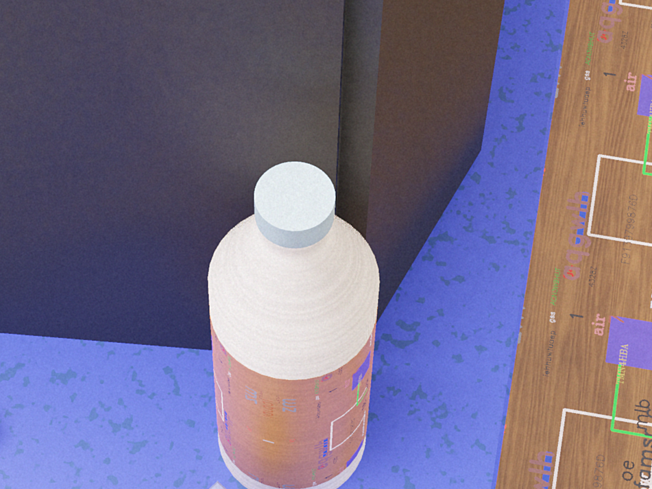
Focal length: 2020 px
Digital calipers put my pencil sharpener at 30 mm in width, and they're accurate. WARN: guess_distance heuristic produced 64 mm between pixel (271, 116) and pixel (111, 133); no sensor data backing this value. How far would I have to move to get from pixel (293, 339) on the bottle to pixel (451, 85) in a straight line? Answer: Roughly 156 mm in a straight line.
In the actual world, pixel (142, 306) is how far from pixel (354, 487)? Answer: About 127 mm.
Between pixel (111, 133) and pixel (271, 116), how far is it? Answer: Roughly 67 mm.
